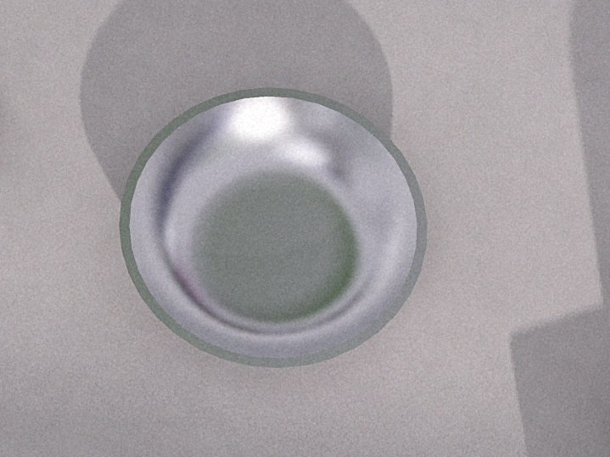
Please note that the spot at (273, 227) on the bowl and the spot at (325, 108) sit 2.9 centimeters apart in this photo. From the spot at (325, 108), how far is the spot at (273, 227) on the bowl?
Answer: 2.9 centimeters.
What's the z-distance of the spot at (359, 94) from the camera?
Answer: 64.1 centimeters.
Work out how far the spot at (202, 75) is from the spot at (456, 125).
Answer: 5.9 centimeters.
